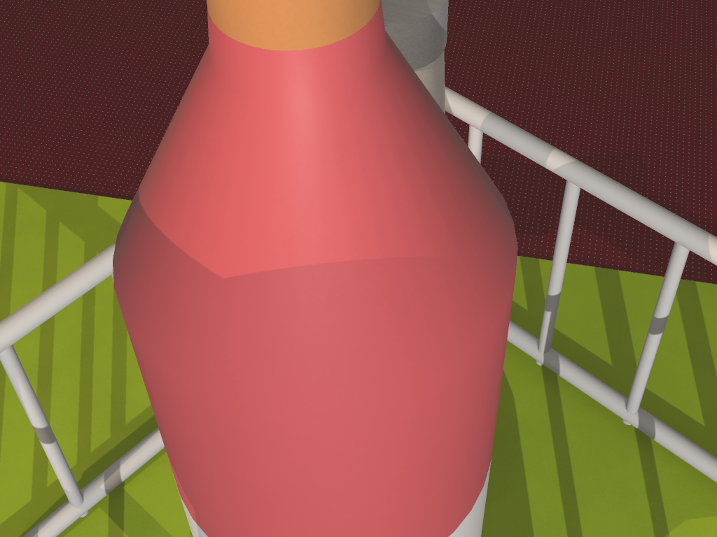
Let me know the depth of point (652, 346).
420 mm.
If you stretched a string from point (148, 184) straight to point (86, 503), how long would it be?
266 mm.
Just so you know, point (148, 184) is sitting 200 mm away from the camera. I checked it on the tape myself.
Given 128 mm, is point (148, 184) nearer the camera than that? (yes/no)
No.
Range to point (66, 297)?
345 mm.
